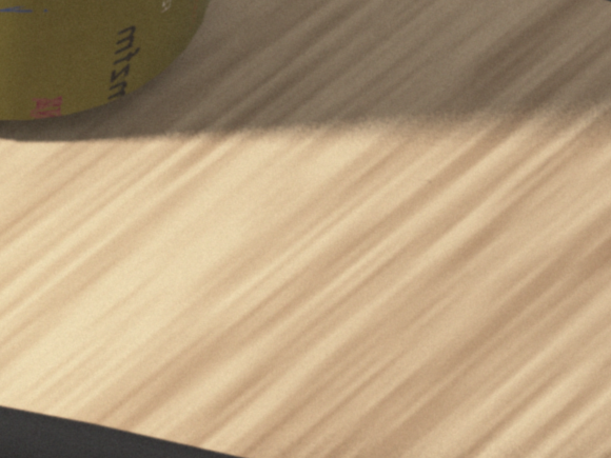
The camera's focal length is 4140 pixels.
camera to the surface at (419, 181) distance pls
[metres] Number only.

0.695

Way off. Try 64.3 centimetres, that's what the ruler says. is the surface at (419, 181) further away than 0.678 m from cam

no

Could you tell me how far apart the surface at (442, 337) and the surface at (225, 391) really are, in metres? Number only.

0.035

